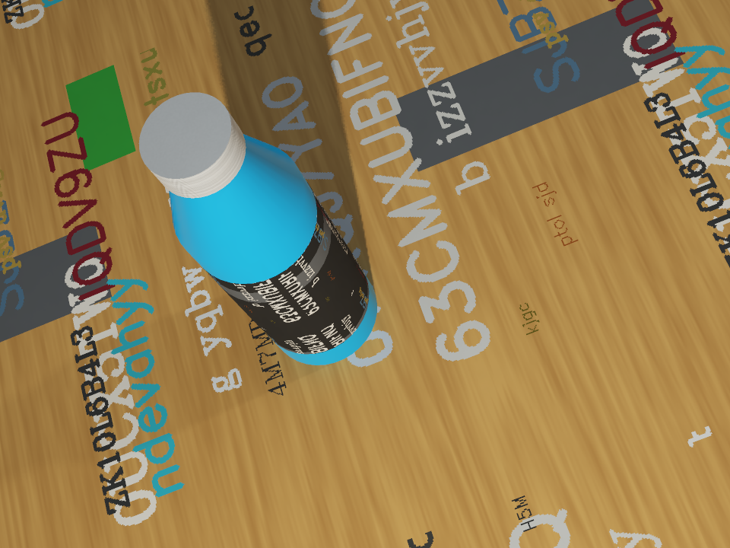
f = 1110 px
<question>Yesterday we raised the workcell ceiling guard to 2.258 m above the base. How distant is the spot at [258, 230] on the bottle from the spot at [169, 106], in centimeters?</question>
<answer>4.9 centimeters</answer>
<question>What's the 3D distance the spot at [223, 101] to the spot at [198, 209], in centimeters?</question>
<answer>19 centimeters</answer>
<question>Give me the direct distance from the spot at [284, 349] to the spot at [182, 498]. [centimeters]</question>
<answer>7.4 centimeters</answer>
